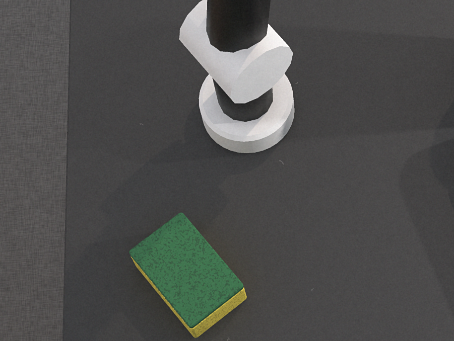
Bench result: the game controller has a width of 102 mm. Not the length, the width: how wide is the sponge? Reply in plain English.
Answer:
Measured across, the sponge comes to 64 mm.
